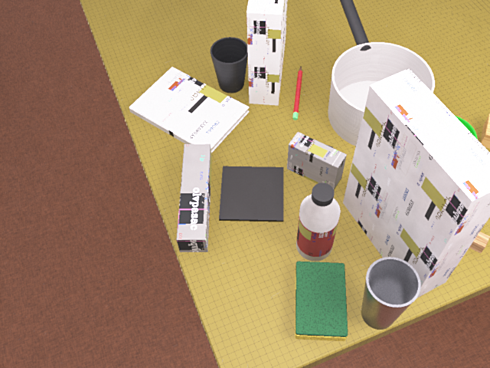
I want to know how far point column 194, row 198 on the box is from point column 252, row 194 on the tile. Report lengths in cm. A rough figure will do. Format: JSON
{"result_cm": 10}
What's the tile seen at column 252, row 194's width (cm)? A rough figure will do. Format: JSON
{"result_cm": 11}
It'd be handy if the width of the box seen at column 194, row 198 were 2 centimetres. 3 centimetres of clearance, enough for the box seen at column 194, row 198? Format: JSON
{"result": false}
